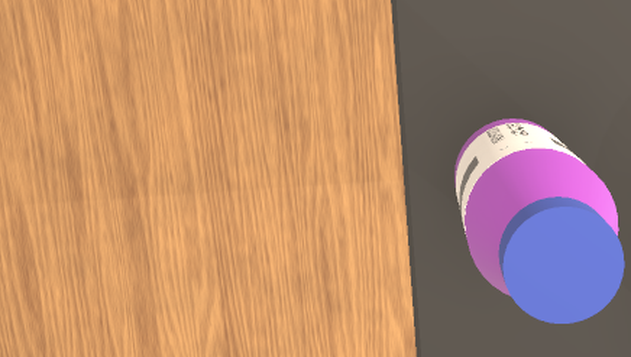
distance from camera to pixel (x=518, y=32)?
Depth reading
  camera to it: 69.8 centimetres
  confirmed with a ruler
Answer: 69.8 centimetres.
